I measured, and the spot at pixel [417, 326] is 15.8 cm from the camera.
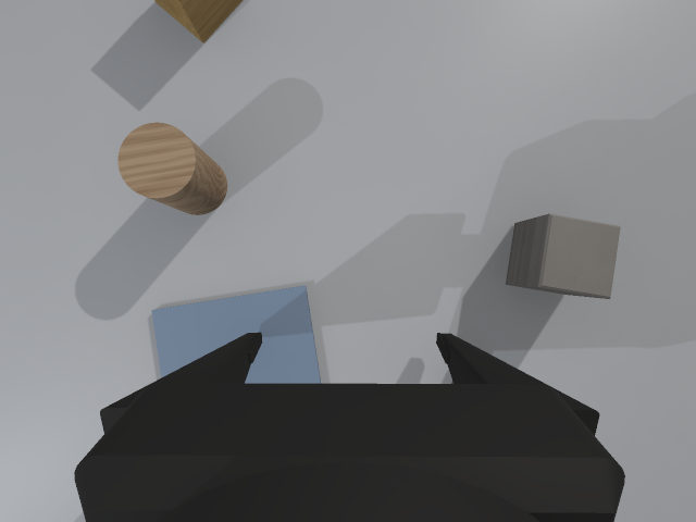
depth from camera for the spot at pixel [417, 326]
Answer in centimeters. 15.8 centimeters
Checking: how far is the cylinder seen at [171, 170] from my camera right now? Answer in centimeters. roughly 12 centimeters
